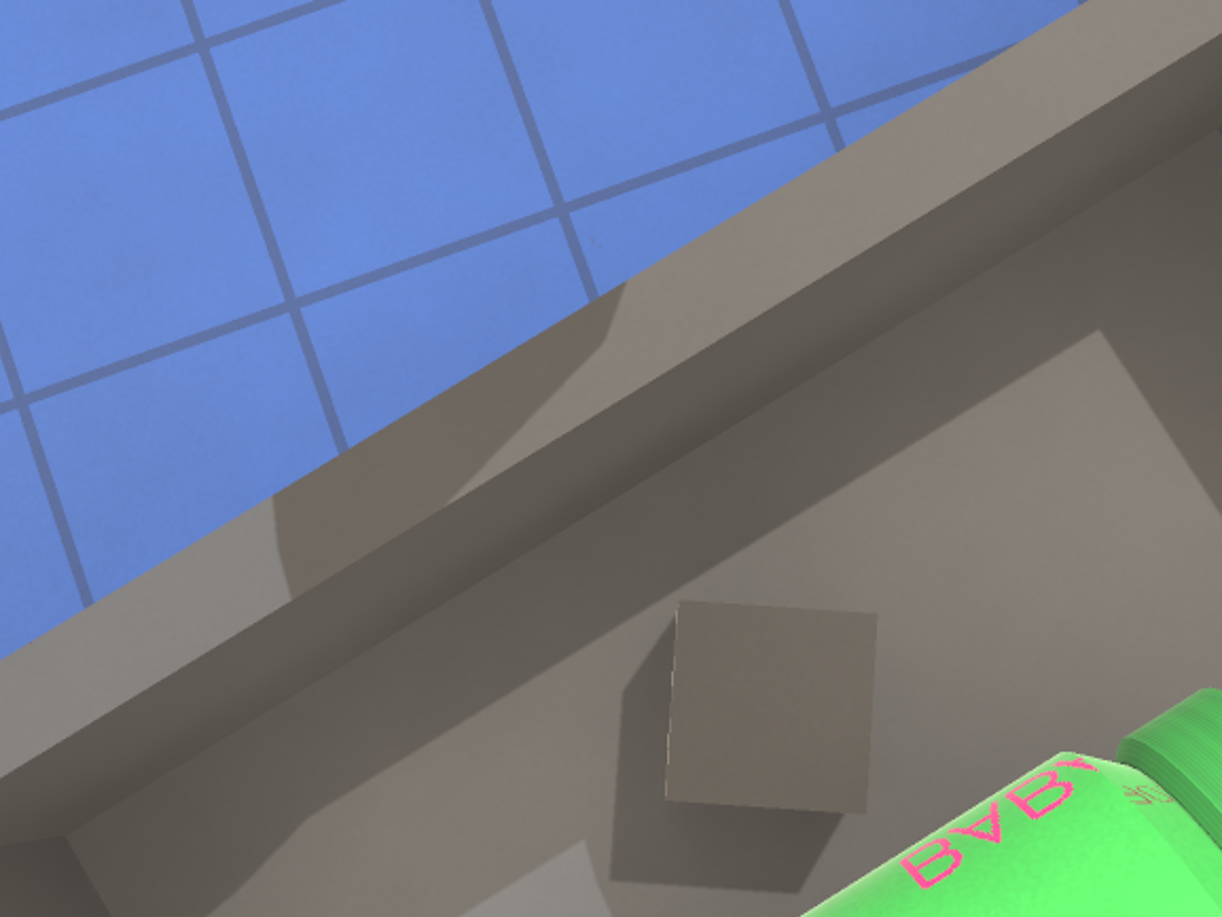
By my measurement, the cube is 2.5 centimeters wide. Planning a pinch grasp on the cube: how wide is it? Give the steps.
True size ≈ 2.5 cm (as stated)
So the width is 2.5 cm.
